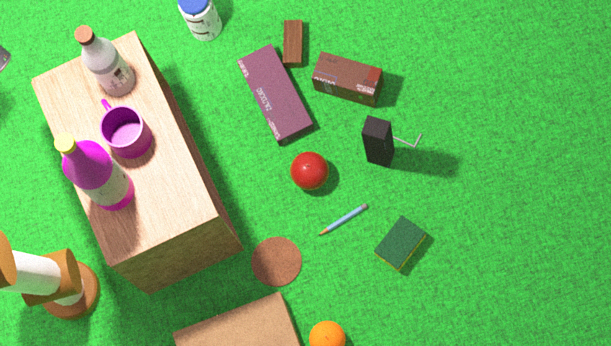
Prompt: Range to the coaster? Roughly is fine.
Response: The camera is 8 ft from the coaster.

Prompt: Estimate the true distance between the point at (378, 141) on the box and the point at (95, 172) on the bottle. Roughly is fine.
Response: That's roughly 2 ft.

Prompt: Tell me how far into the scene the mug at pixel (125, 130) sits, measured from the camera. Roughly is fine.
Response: Close to 7 ft.

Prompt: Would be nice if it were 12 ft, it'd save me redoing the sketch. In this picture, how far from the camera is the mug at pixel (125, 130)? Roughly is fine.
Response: Approximately 7 ft.

